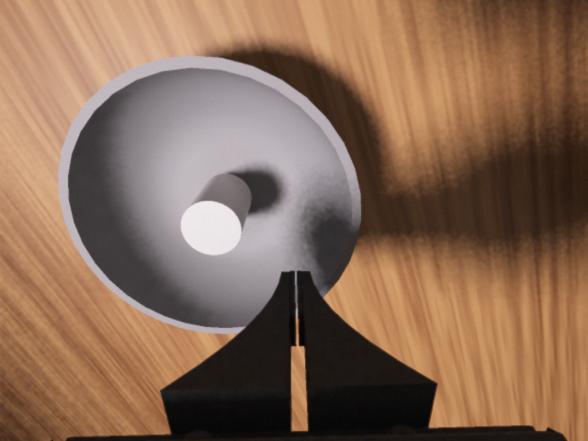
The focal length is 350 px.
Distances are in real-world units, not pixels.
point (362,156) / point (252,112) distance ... 2 inches
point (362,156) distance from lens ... 5 inches
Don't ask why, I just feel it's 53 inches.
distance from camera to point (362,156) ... 5 inches
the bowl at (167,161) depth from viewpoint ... 5 inches
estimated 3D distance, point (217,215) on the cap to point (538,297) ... 6 inches
